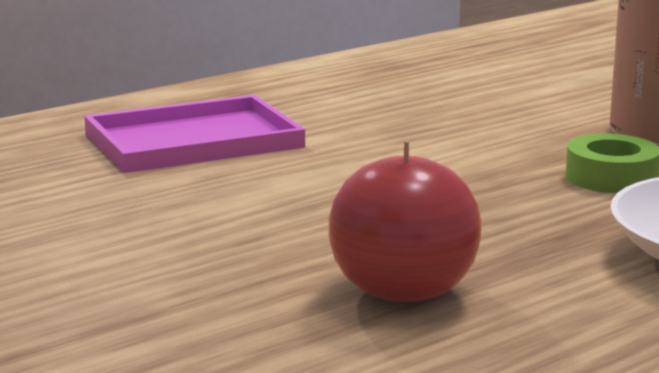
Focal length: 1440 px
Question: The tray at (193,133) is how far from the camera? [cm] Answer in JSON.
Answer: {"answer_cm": 93.5}

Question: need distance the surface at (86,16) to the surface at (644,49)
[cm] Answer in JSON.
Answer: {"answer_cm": 55.3}

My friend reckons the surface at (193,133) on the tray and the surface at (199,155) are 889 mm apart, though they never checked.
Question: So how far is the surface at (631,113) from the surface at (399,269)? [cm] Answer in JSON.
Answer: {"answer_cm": 31.5}

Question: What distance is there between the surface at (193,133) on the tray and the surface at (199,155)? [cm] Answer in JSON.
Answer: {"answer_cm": 5.1}

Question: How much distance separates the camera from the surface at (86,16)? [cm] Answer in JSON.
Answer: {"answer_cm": 126.5}

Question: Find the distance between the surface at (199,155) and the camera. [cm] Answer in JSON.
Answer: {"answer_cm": 88.8}

